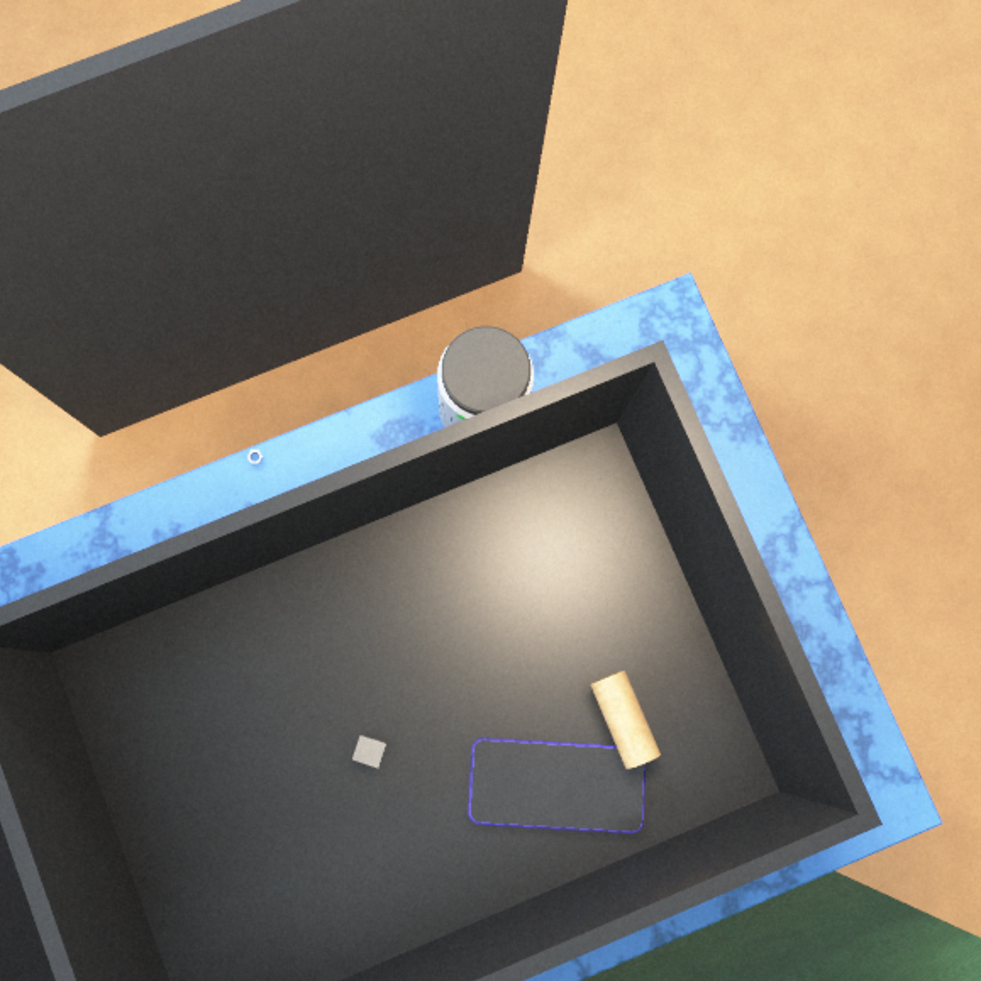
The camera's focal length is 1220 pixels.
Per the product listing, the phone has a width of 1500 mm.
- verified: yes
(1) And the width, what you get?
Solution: Roughly 75 mm. The 1500 mm figure must have the wrong number or unit.
